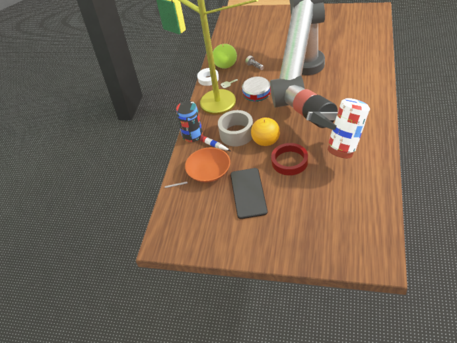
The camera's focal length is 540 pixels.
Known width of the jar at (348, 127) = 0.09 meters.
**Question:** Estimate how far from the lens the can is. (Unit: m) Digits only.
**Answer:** 2.18

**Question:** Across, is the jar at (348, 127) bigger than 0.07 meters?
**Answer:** Yep.

